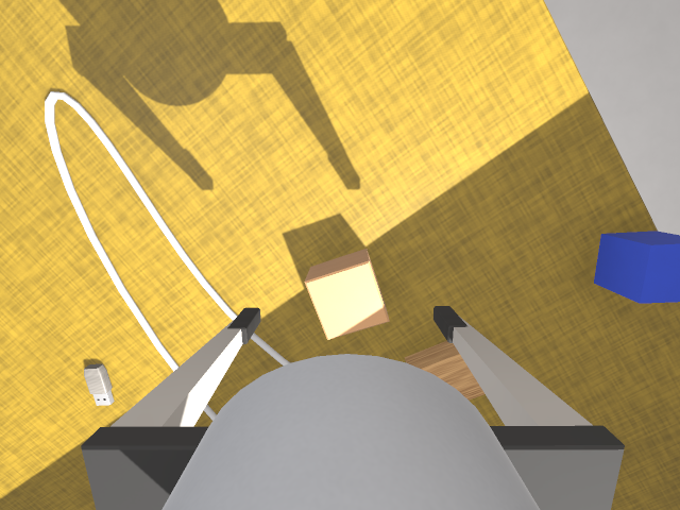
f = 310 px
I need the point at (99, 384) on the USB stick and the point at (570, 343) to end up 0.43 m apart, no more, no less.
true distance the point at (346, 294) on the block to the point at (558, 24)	1.093 m
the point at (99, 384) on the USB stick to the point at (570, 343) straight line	0.366 m
